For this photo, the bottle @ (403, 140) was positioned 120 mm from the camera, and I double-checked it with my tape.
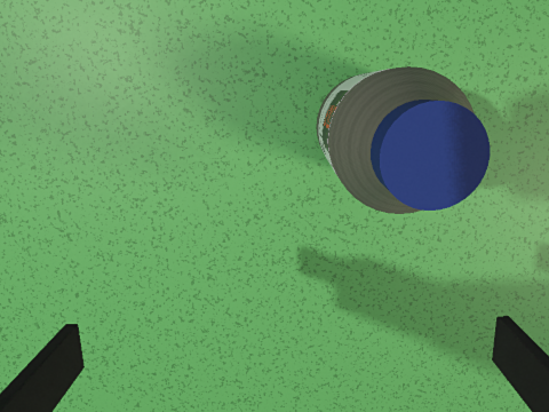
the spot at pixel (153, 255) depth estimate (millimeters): 242
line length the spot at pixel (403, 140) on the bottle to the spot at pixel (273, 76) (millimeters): 113
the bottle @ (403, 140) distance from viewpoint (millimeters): 120
